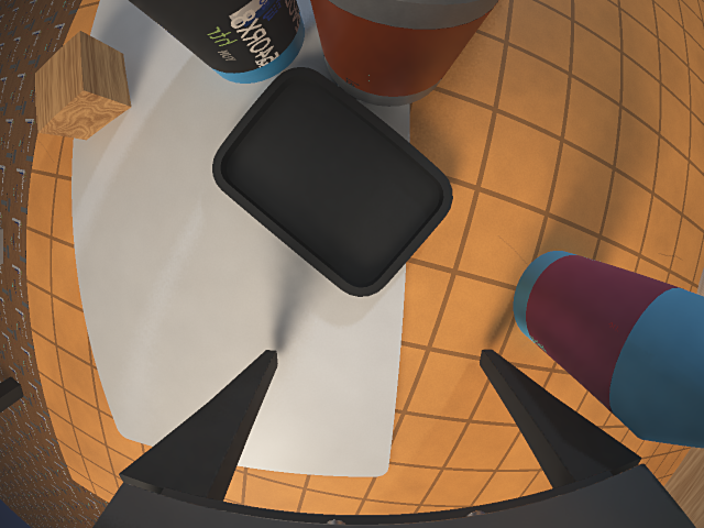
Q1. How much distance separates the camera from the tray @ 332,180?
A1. 5.6 in

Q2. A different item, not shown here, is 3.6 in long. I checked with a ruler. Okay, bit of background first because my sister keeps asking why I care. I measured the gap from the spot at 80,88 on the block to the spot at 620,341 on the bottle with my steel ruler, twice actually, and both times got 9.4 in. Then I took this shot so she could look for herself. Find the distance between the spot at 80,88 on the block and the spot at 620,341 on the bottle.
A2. 9.4 in

